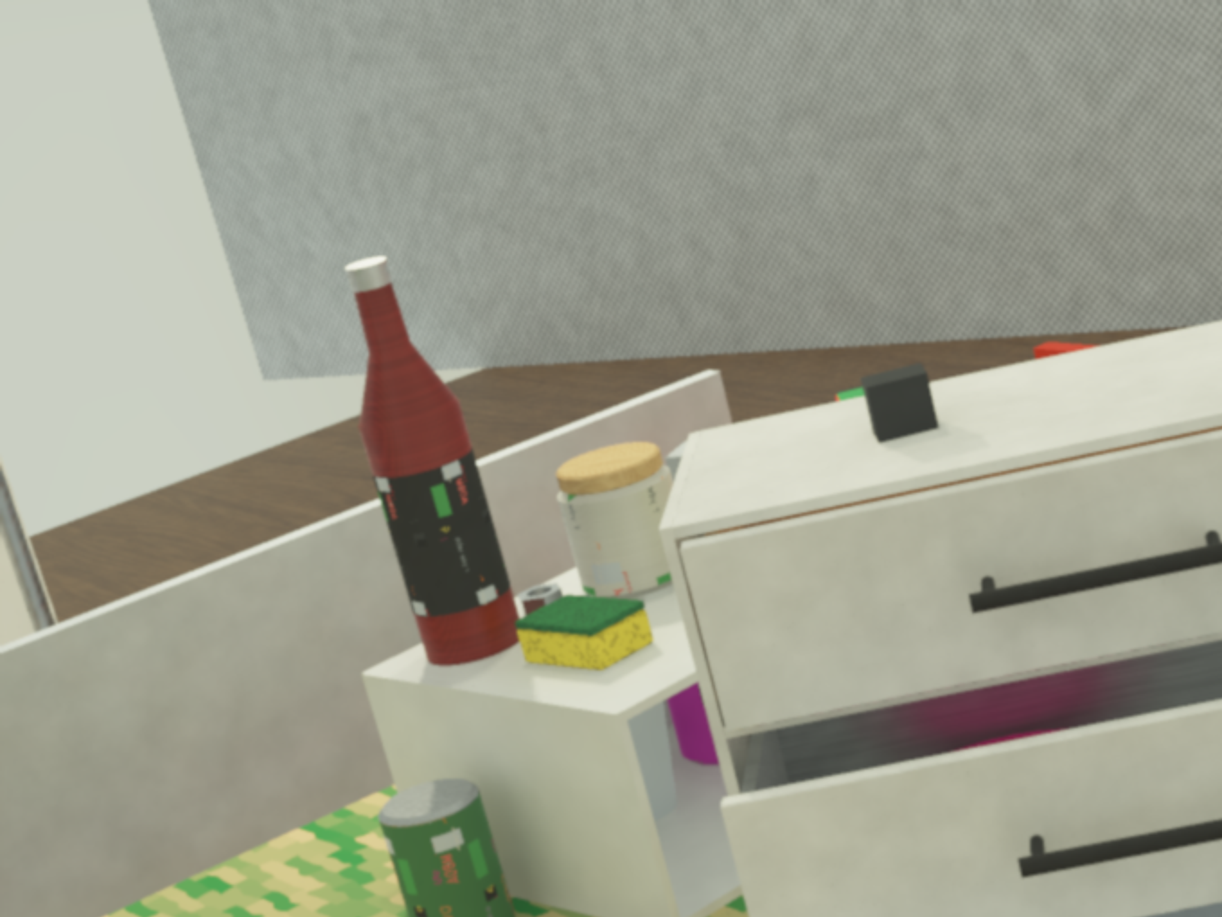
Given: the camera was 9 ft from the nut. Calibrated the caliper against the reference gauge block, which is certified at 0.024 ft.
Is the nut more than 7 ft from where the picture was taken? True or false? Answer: true
